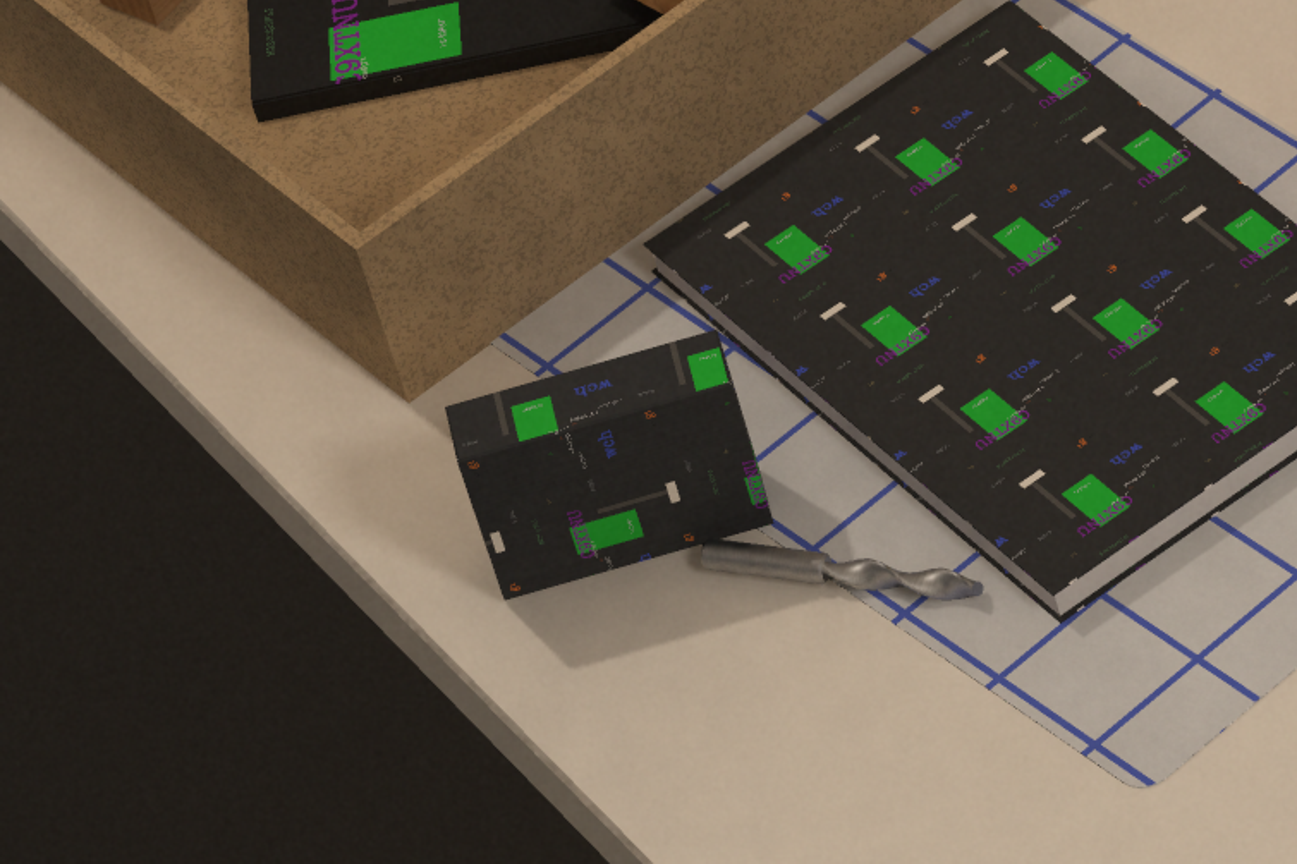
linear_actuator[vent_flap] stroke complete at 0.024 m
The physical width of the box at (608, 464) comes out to 0.09 m.
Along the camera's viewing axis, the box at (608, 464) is 2.72 m out.
